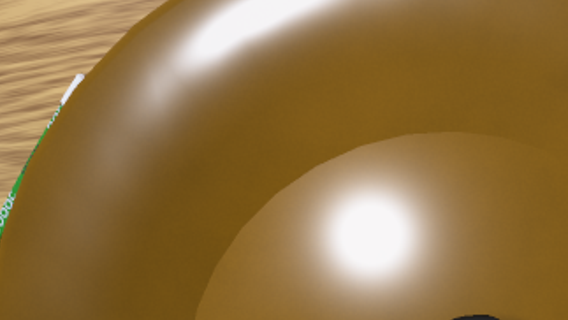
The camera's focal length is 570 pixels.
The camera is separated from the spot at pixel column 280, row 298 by 15 centimeters.
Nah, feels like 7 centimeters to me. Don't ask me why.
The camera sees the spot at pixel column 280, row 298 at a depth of 15 centimeters.
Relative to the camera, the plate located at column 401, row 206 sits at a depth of 15 centimeters.
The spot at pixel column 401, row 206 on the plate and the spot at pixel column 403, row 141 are 2 centimeters apart.
